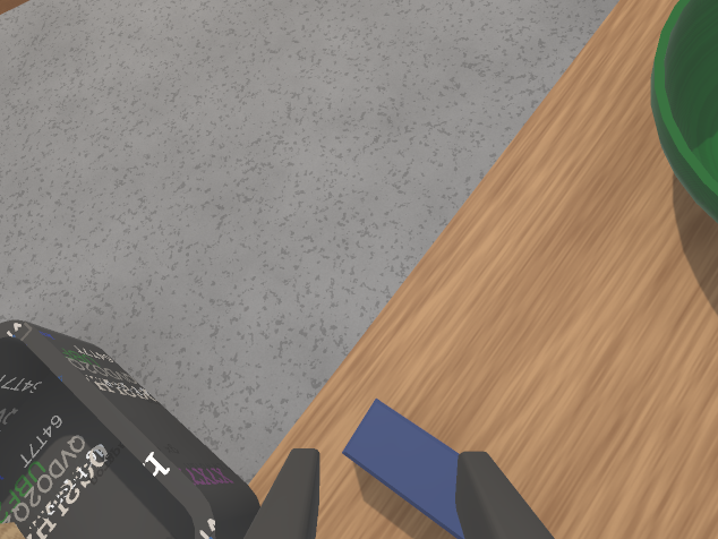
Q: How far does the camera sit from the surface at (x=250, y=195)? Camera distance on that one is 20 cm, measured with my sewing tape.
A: 20 cm.
